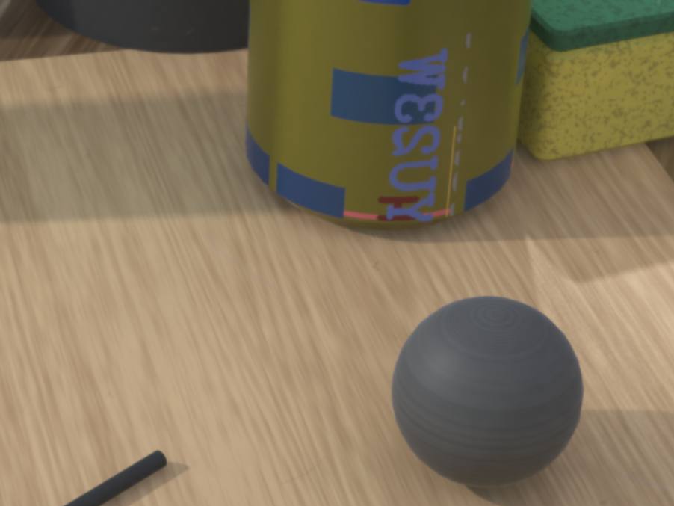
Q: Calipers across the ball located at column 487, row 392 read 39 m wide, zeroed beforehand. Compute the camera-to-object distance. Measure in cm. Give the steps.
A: 39 m can't be right, so I'll go by the picture.
True size ~ 3.9 cm
Edge pixels: (419, 459), (554, 324)
Apparent size = sqrt((554 - 419)**2 + (459 - 324)**2) = 191 px
Focal length ~ 2260 px
Distance = focal length * true size / apparent size = 2260 * 3.9 / 191 = 46.1 cm
